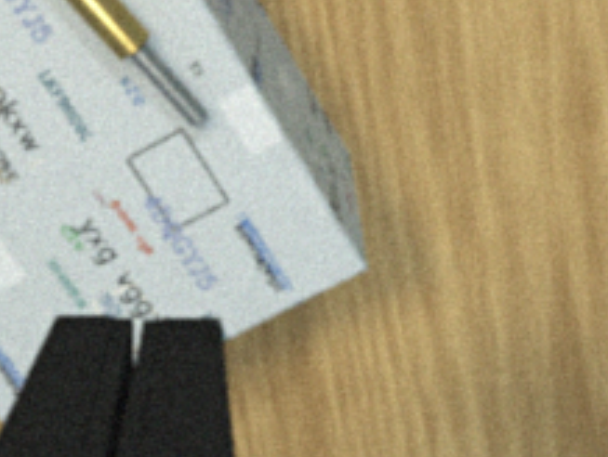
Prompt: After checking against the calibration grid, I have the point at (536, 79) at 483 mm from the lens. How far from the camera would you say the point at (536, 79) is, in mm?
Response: 483

